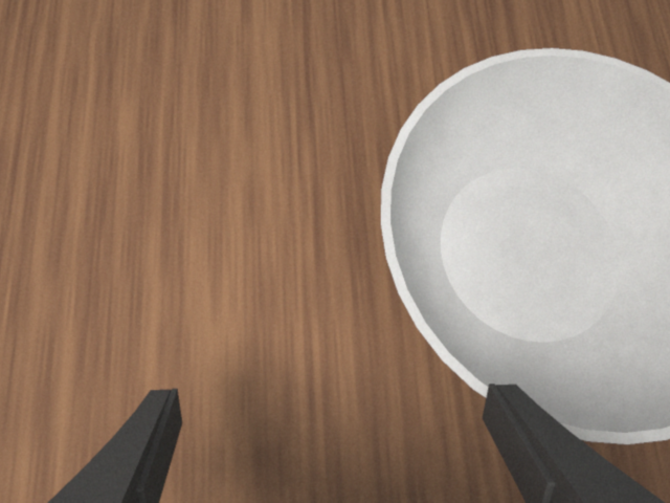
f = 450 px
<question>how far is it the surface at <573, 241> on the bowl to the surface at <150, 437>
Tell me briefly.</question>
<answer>Somewhere around 16.7cm.</answer>
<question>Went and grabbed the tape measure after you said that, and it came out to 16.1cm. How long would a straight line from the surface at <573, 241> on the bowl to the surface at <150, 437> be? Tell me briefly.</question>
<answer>16.1cm</answer>
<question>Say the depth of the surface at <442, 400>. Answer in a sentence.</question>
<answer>That's 16.3cm.</answer>
